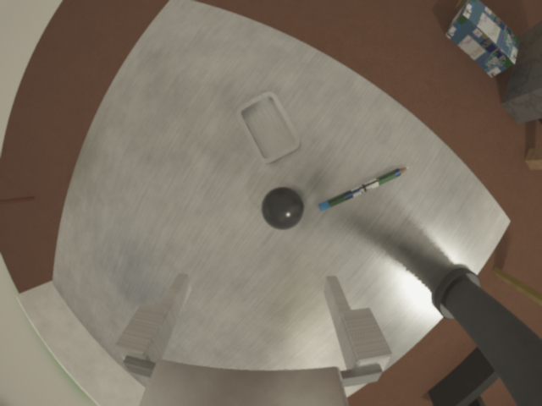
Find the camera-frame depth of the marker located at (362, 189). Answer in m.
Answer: Estimated at 0.299 m.
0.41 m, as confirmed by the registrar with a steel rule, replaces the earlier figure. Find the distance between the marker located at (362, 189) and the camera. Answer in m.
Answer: From what you told me, 0.41 m.
